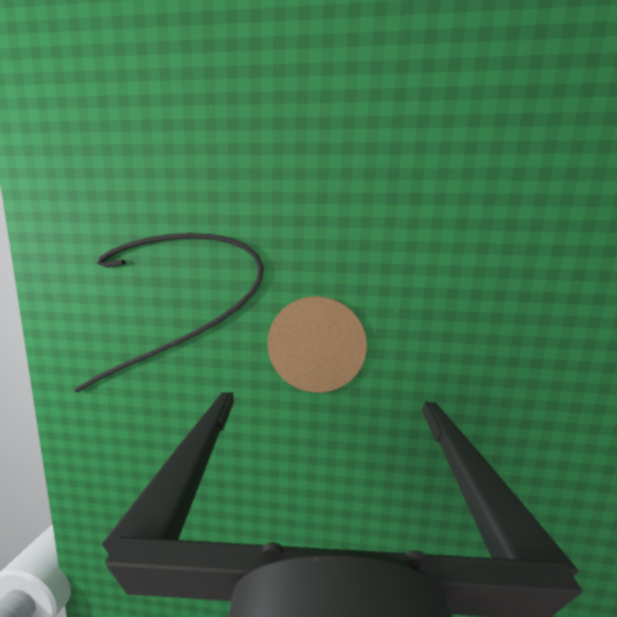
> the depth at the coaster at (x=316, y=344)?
0.243 metres
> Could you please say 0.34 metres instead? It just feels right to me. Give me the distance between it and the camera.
0.243 metres
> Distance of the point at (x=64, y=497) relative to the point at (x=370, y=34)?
0.578 metres
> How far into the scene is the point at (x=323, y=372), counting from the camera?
0.247 metres
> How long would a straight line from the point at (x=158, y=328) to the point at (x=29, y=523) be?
1.738 metres
